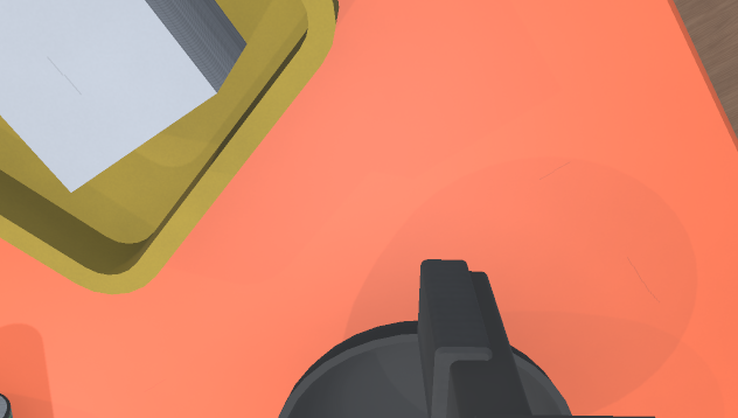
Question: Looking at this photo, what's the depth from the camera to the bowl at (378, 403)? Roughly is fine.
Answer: 0.28 m

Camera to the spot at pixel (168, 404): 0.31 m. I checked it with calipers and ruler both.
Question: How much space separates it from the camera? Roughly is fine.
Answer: 0.31 m

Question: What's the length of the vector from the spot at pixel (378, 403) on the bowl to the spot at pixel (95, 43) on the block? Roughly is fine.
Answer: 0.19 m

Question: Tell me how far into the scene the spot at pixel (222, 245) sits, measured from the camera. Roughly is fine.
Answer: 0.27 m

